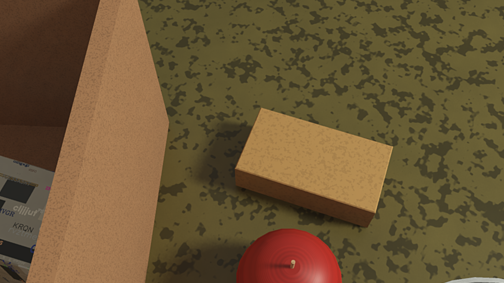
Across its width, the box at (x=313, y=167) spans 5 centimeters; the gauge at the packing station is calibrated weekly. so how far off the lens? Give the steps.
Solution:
Actual size = 5.0 cm (your figure)
Edges: (300, 206), (324, 126)
Apparent size = sqrt((324 - 300)**2 + (206 - 126)**2) = 84 px
Focal length ~ 500 px
Distance from the camera = focal length * actual size / apparent size = 500 * 5.0 / 84 = 29.8 cm
